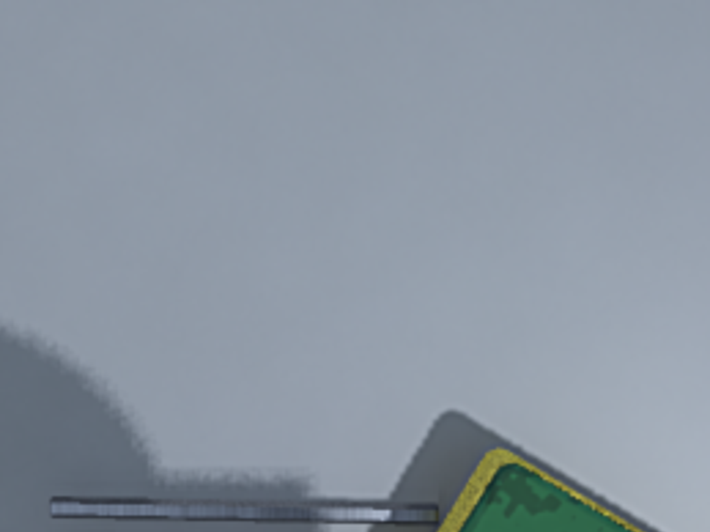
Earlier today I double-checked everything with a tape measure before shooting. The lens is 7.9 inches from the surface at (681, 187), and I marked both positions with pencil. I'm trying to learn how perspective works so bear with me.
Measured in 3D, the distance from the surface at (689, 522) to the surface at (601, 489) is 0.5 inches.
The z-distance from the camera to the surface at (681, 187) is 7.9 inches.
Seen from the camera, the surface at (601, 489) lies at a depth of 7.9 inches.
